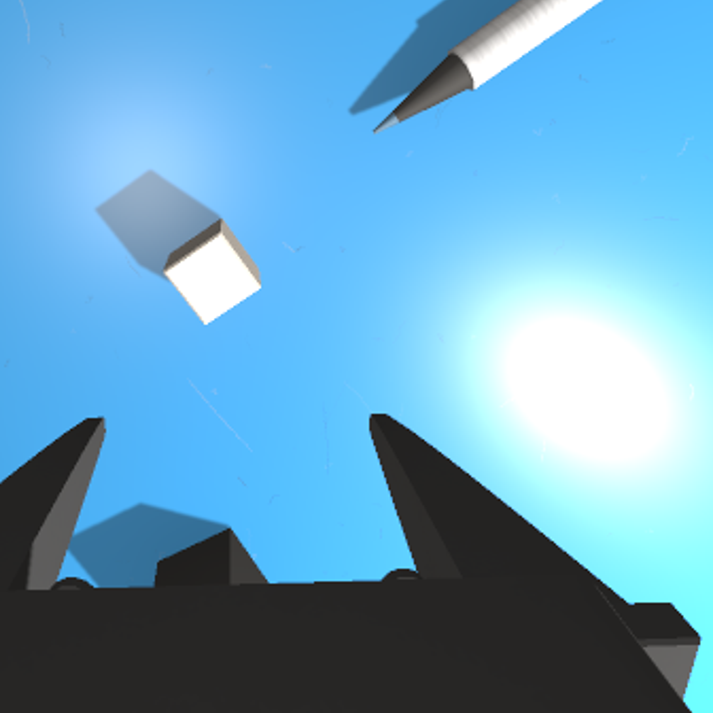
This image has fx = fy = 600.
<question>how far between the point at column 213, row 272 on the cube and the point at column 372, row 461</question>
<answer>12.5 centimeters</answer>
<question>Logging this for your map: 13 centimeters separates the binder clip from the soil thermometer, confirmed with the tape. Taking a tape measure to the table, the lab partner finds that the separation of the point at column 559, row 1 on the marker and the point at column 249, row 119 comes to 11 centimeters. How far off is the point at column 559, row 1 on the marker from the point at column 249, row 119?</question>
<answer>11 centimeters</answer>
